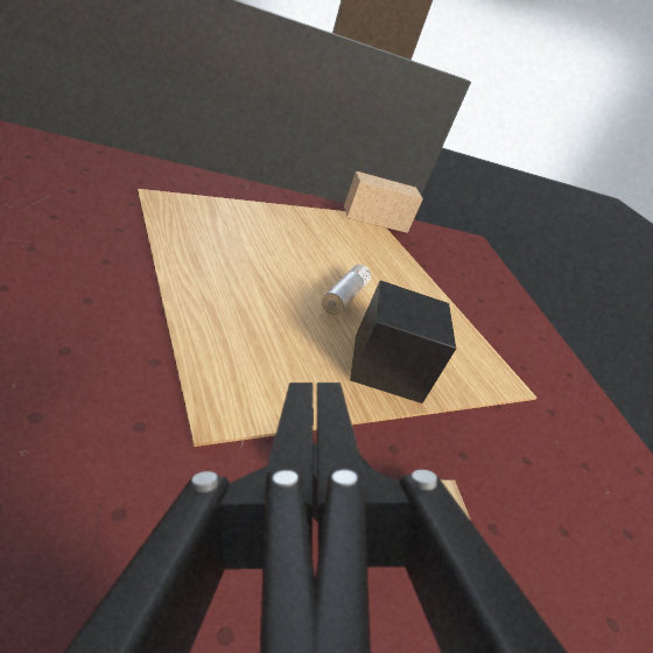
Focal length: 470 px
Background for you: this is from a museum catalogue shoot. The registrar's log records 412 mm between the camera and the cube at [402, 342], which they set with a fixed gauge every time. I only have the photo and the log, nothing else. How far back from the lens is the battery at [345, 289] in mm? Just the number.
522
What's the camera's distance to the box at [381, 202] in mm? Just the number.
730
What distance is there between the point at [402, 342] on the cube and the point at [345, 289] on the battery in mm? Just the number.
131
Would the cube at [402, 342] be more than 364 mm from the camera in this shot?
Yes.
